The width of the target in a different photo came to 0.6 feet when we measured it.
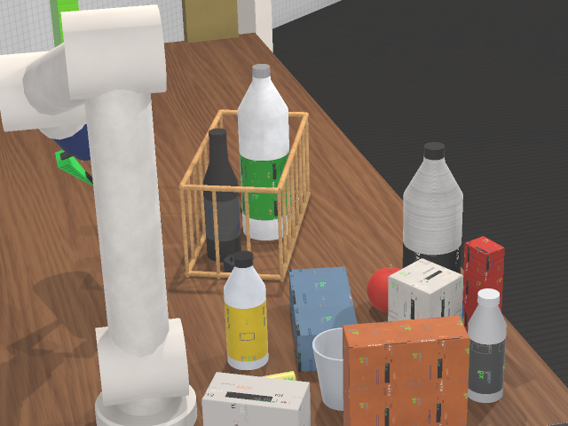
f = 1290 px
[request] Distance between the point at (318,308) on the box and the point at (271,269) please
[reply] Roughly 0.9 feet.
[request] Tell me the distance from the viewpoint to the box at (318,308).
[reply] 6.4 feet.
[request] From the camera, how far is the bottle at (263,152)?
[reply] 7.3 feet, roughly.
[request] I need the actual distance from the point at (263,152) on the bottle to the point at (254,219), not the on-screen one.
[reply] Just about 0.4 feet.
